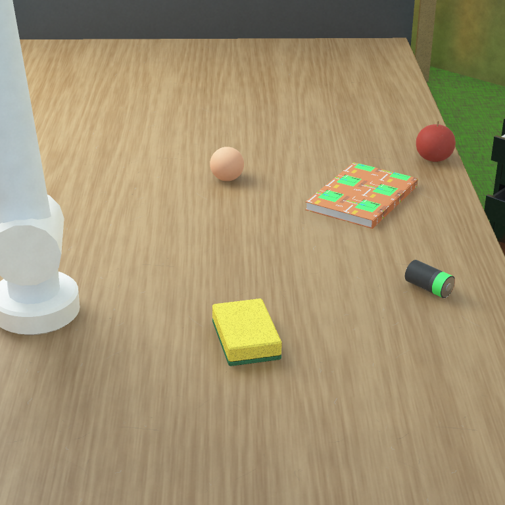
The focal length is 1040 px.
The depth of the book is 5 ft.
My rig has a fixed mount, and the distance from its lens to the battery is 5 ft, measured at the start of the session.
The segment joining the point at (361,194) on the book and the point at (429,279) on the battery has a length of 1 ft.
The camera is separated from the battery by 5 ft.
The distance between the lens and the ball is 6 ft.
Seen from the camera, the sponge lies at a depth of 5 ft.
